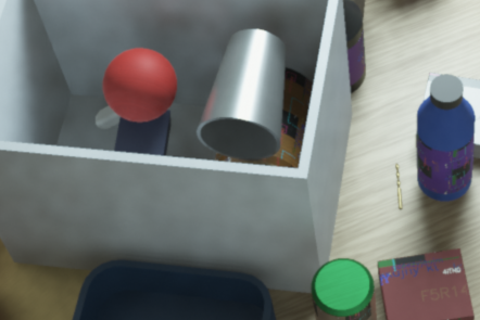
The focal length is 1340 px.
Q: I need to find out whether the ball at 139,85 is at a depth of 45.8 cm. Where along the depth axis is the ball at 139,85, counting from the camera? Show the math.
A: True size ≈ 6.4 cm
Opposite edges: (103, 84), (176, 84)
Size in the image = 176 - 103 = 73 px
Distance = focal length × true size / size in the image = 1340 × 6.4 / 73 = 117.5 cm
